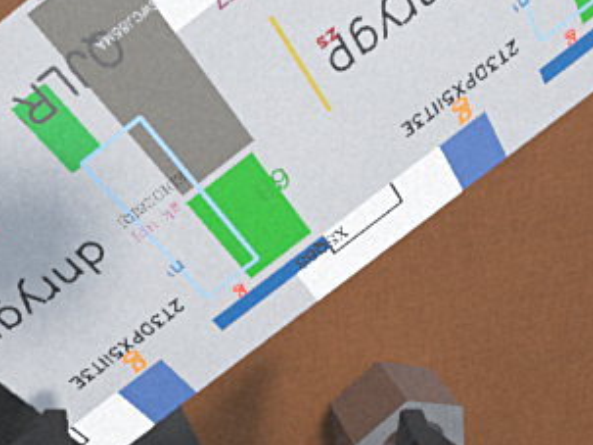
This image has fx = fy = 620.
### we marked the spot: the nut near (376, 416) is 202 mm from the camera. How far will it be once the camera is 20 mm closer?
182 mm

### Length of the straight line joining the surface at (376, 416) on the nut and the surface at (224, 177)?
106 mm

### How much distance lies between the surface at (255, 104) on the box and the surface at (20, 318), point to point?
69 mm

